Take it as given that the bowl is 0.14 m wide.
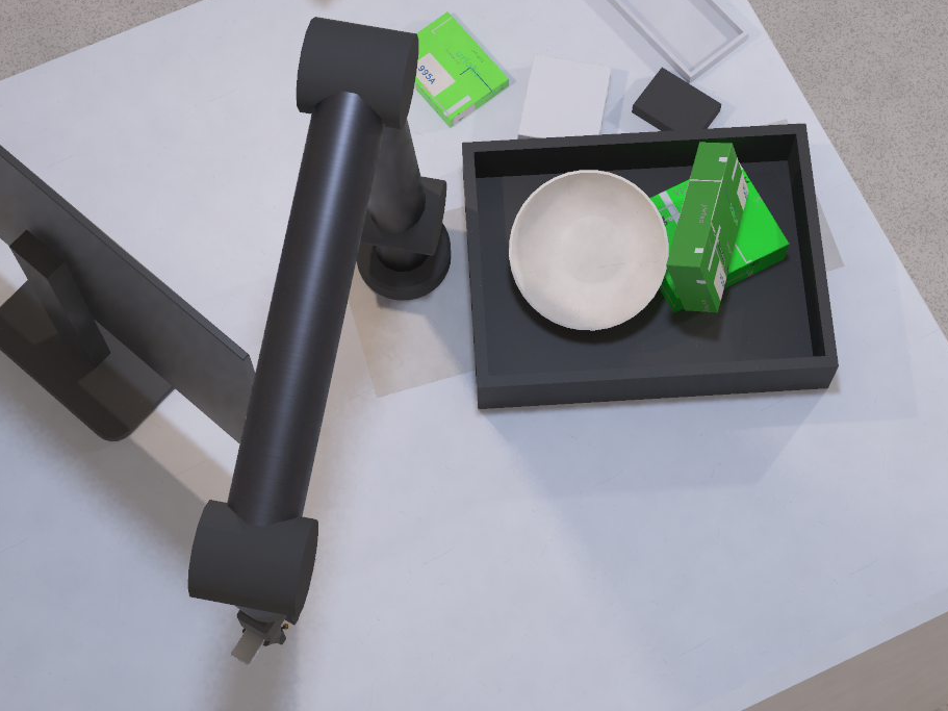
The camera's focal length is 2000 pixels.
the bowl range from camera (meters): 1.8
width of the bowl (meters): 0.14
